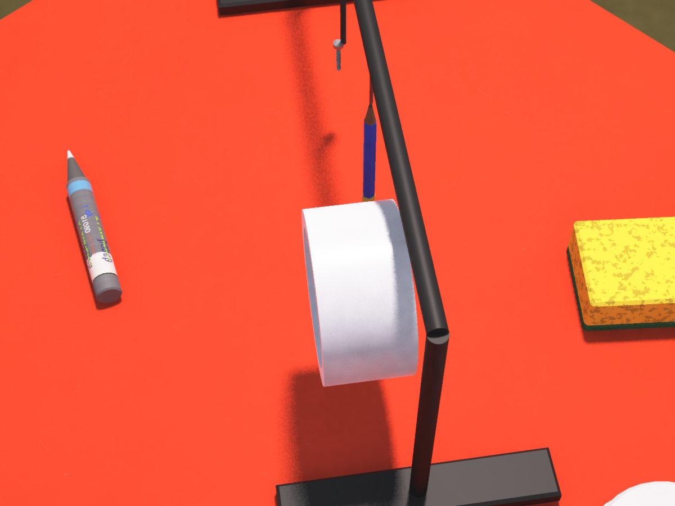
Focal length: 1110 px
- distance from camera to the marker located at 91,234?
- 73 cm, roughly.
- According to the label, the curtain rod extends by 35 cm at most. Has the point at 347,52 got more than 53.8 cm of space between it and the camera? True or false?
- True
